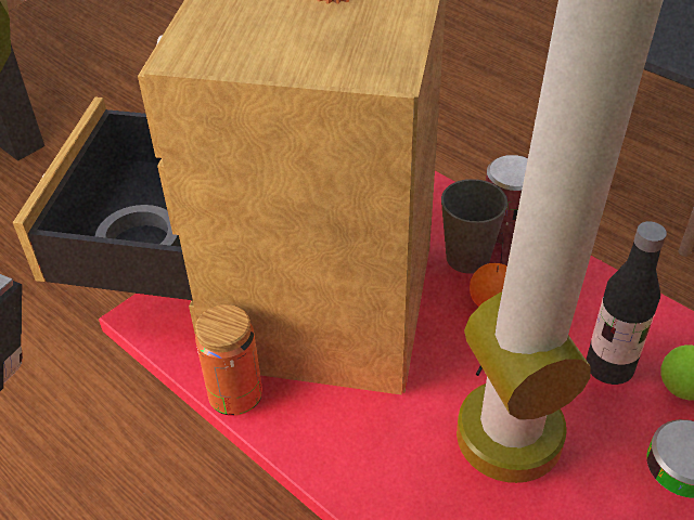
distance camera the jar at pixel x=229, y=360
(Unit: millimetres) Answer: Approximately 981 mm.
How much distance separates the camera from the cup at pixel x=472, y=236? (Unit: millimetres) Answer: 1157 mm.
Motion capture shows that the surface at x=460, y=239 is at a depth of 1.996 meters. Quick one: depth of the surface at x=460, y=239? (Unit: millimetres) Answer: That's given as 1996 mm.
